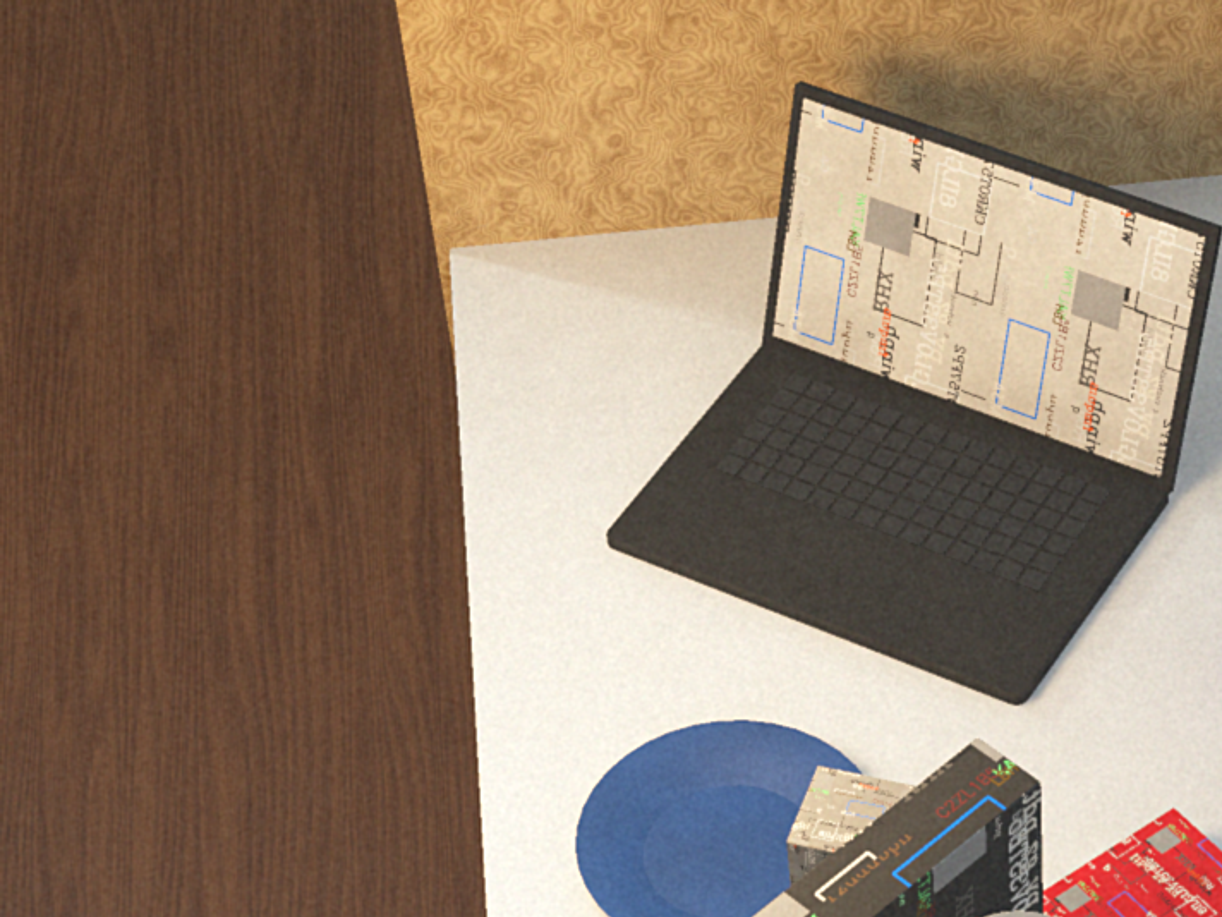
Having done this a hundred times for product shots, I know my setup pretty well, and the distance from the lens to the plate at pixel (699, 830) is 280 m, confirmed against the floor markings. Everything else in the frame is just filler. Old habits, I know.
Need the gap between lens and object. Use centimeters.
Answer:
Roughly 278 centimetres. The 280 m figure must have the wrong number or unit.
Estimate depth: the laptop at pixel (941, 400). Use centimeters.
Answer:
about 304 centimetres
